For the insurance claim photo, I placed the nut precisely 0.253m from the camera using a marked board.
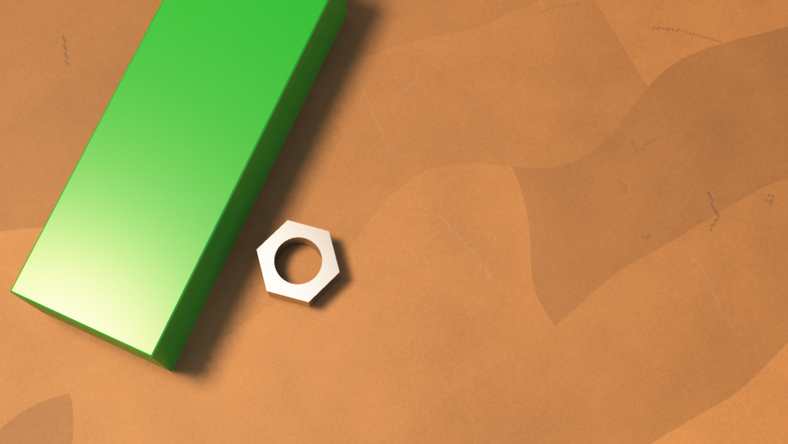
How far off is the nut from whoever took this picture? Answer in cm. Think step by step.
Depth = 25.3 cm (given)
Answer: 25.3 cm
